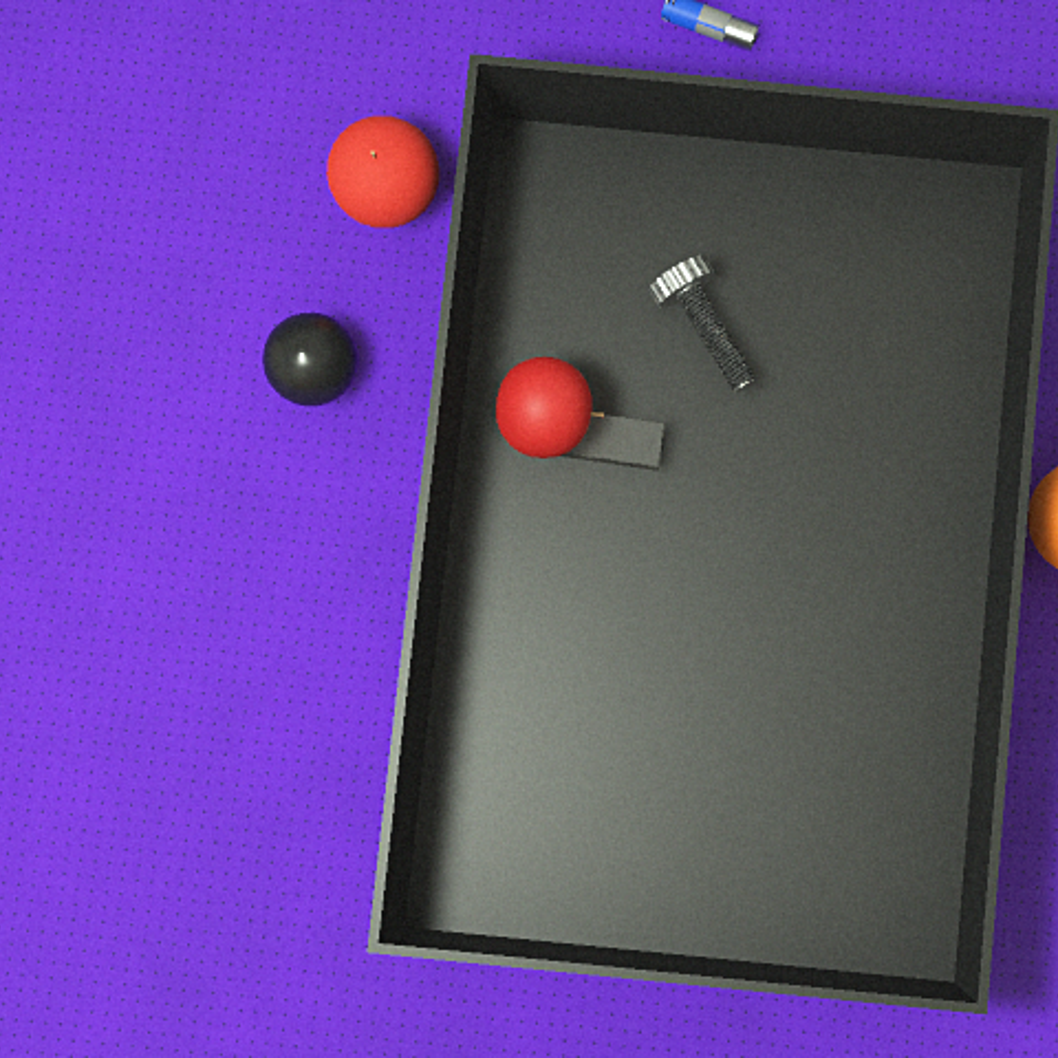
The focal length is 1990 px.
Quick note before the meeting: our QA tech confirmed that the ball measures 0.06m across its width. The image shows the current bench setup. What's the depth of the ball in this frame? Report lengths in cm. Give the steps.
Actual span = 6.0 cm (as stated)
Opposite edges: (263, 359), (358, 359)
Span in the image = 358 − 263 = 95 px
Distance from the camera = focal length × actual span ÷ span in the image = 1990 × 6.0 ÷ 95 = 125.7 cm
